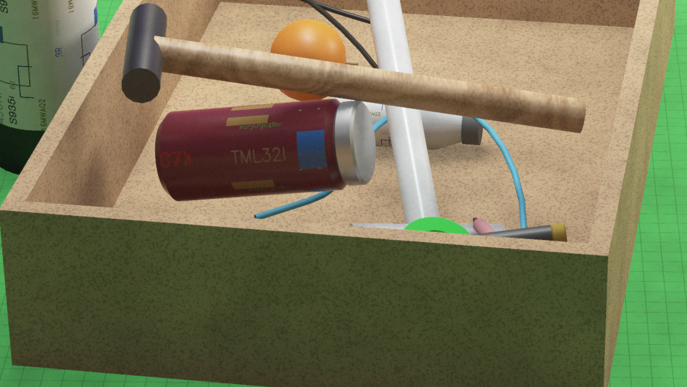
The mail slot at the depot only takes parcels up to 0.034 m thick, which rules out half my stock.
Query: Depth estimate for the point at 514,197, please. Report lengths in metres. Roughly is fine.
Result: ~2.1 m
